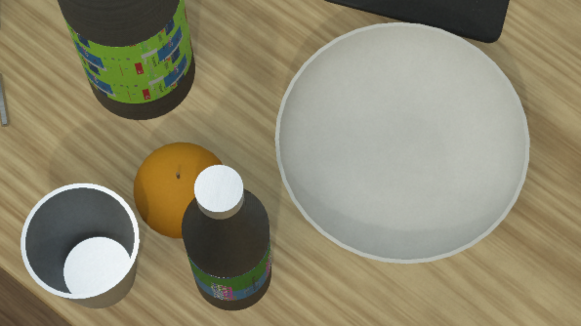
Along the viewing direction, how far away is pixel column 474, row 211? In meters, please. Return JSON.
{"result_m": 1.037}
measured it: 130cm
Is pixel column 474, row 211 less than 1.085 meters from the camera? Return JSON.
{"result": false}
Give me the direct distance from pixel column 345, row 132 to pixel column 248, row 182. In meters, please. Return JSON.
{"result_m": 0.109}
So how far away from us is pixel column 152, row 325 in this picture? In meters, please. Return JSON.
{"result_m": 1.289}
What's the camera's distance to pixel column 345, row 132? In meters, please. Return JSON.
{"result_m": 1.342}
